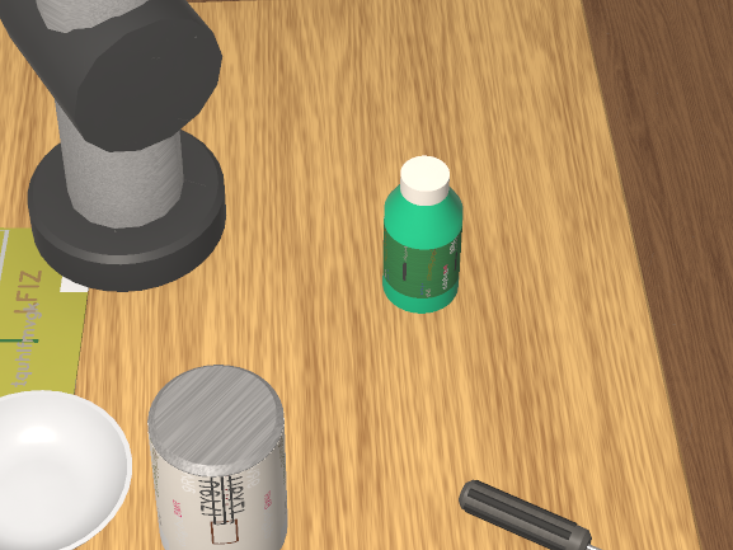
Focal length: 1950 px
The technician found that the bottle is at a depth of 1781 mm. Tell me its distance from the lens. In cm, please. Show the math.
Distance ≈ 178.1 cm (given)
No estimate is needed, so the answer is 178.1 cm.
